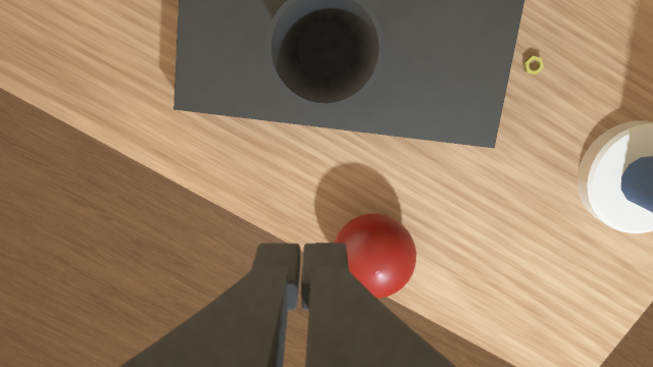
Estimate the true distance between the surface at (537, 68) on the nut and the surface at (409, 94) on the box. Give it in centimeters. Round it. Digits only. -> 11
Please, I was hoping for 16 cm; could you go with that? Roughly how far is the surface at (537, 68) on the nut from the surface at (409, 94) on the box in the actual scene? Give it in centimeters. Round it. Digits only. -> 11
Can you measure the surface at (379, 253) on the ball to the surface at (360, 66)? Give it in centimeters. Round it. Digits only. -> 13
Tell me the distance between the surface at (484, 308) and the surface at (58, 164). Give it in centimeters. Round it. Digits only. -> 106
